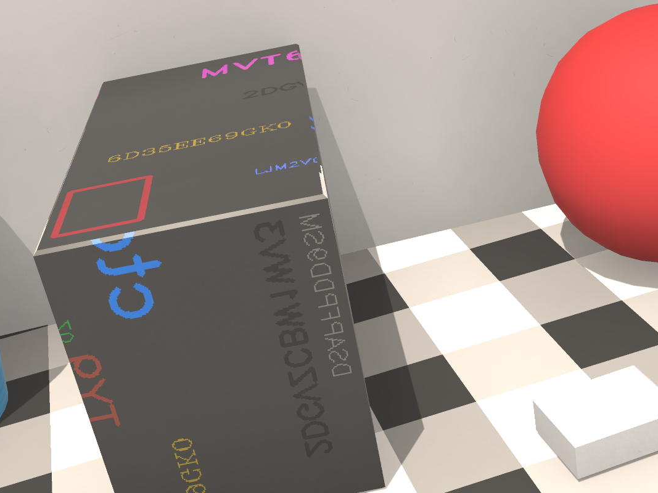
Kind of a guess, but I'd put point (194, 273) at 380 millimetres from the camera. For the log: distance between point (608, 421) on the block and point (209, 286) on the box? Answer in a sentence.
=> They're about 98 millimetres apart.
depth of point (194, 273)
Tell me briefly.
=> Depth: 227 millimetres.
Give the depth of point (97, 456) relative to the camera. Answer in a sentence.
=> It's roughly 290 millimetres from the lens.
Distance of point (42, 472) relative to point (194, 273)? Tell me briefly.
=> Around 96 millimetres.
